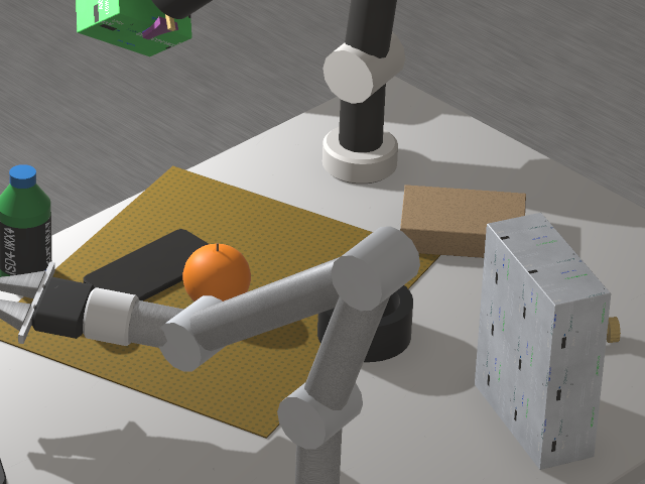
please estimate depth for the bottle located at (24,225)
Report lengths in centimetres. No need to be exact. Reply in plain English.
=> Somewhere near 341 cm.
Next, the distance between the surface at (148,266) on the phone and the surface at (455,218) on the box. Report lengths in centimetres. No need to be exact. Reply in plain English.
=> 36 cm
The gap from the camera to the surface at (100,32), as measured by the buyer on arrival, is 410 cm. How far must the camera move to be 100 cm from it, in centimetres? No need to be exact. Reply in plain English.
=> That comes to 310 cm.
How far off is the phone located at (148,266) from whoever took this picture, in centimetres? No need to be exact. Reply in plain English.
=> The camera is 381 cm from the phone located at (148,266).
